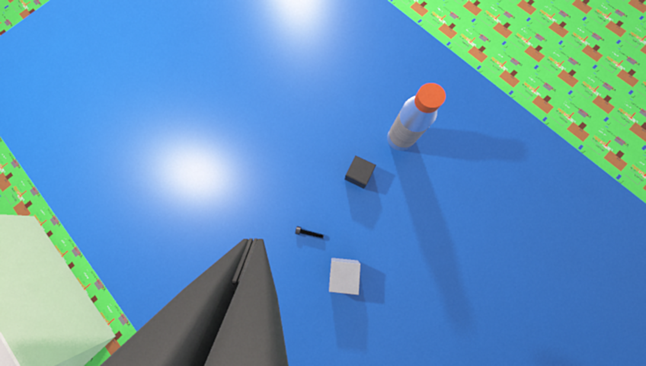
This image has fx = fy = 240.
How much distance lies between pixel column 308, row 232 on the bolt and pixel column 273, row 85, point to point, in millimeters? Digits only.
258

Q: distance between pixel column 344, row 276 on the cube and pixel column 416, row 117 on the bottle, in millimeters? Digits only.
220

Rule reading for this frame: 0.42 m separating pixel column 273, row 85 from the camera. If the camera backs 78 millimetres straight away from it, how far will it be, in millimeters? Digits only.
498

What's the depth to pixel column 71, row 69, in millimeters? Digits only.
443

